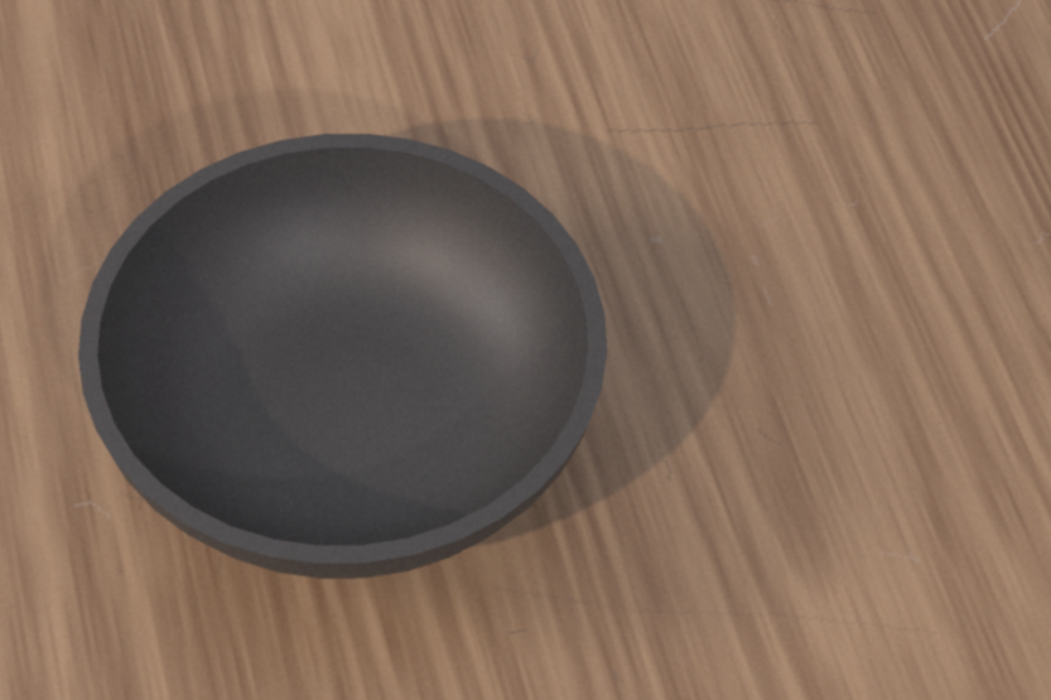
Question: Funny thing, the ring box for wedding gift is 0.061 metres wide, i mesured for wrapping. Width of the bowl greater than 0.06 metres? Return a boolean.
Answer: True

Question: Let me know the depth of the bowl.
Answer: 0.391 metres.

